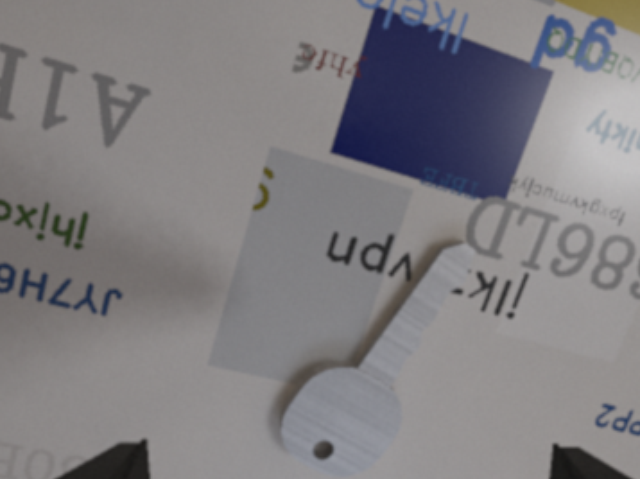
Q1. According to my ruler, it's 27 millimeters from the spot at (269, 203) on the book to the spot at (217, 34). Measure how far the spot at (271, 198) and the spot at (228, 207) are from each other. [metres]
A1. about 0.007 m

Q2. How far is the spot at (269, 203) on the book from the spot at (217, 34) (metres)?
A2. 0.027 m

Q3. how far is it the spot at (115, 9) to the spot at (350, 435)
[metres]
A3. about 0.08 m

